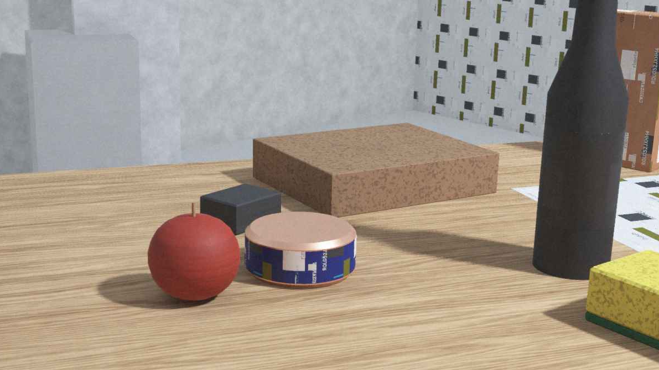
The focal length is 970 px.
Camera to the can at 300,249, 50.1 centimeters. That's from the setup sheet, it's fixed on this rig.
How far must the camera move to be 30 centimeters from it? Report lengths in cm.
20.1 centimeters.
